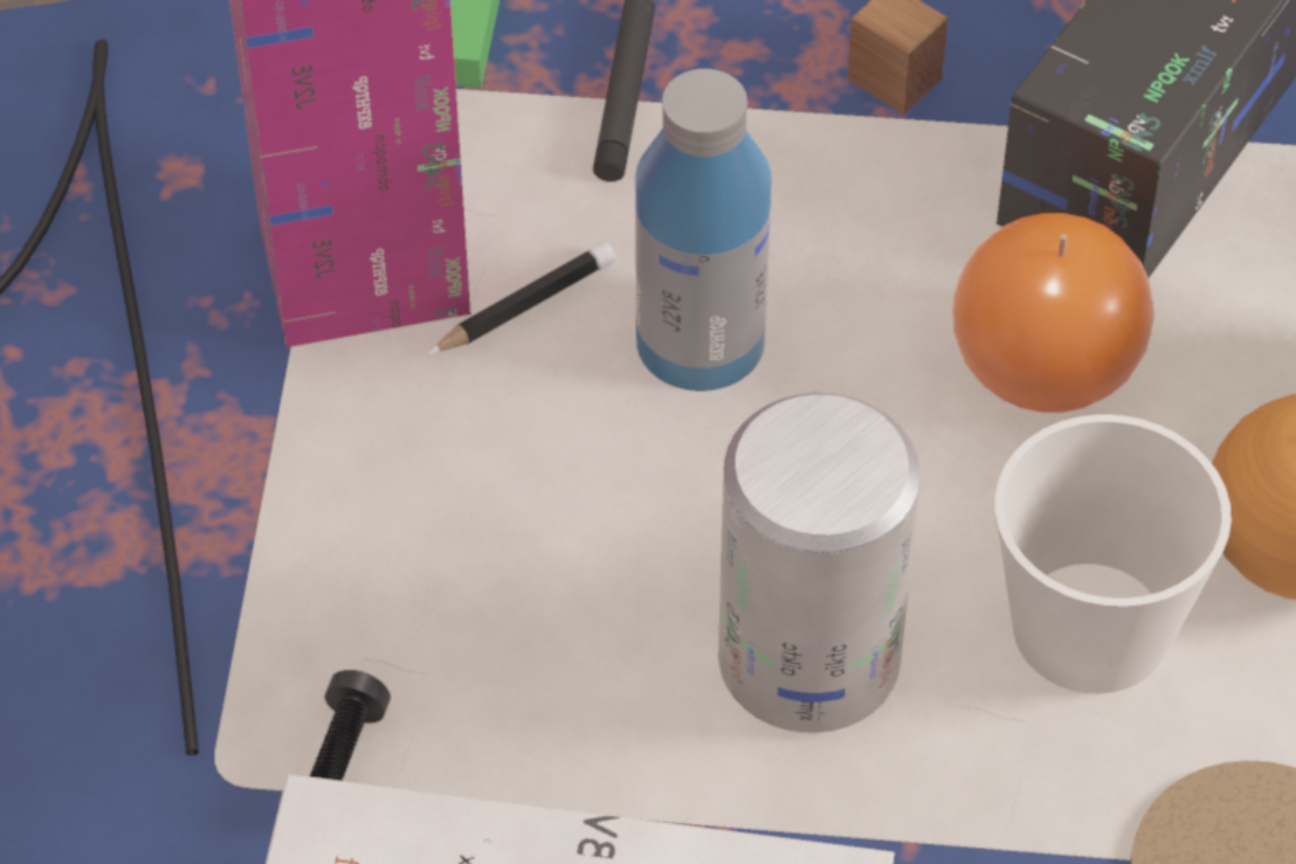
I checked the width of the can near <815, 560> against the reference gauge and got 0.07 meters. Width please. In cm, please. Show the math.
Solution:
Physical size: about 7.0 cm (as stated)
No estimate is needed, so the answer is 7.0 cm.
